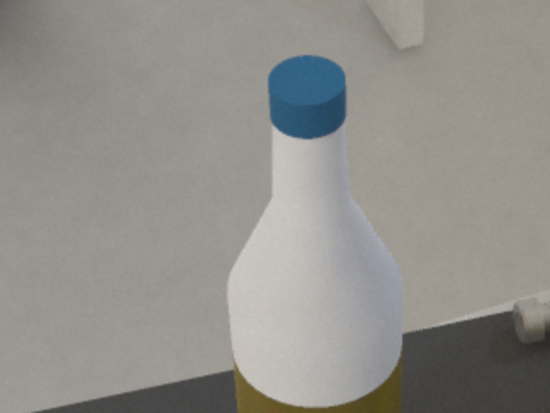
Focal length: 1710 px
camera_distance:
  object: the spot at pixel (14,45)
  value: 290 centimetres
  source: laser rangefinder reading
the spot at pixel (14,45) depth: 290 centimetres
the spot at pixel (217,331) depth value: 241 centimetres
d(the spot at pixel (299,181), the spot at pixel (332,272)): 5 centimetres
